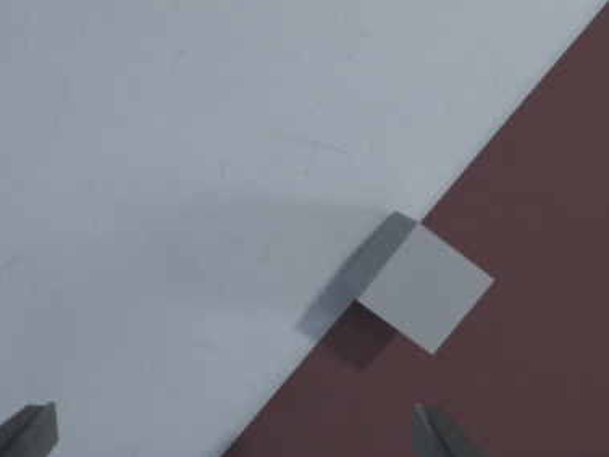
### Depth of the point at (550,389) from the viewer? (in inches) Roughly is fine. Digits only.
8

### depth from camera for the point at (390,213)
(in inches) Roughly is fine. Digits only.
8

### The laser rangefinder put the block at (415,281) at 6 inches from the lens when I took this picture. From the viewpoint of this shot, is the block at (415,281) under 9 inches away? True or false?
true

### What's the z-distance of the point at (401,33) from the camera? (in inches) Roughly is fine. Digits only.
7

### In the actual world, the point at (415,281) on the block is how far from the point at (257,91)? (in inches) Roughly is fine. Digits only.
3

